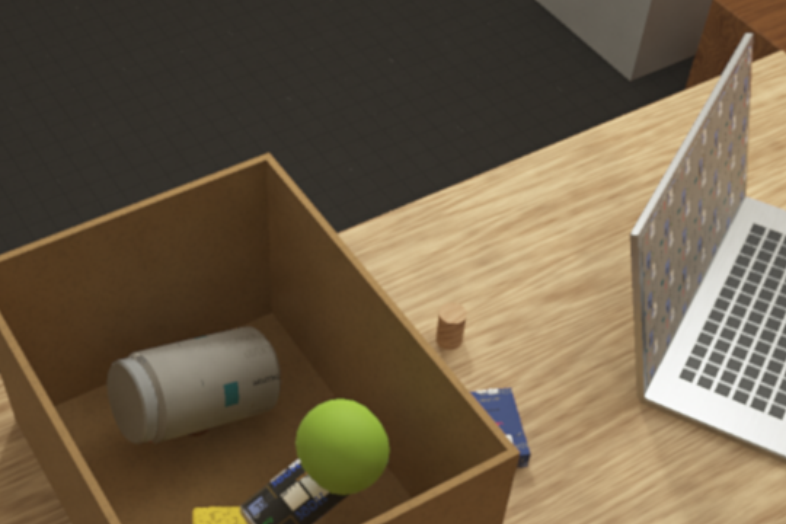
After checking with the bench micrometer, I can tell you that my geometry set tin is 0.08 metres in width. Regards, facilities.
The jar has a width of 0.08 metres.
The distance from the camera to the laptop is 1.3 metres.
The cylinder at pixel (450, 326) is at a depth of 1.25 metres.
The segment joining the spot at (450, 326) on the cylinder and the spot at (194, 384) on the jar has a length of 0.3 metres.
